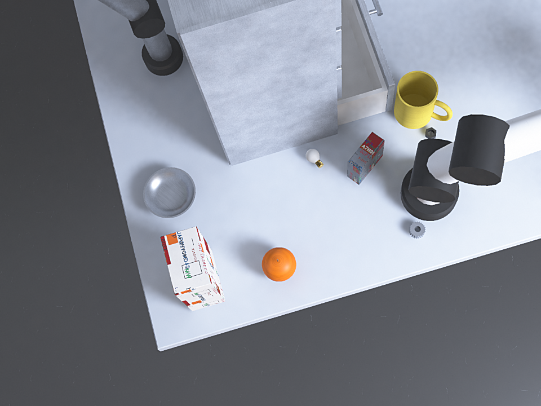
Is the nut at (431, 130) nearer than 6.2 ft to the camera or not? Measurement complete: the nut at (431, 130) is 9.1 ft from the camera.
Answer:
No.
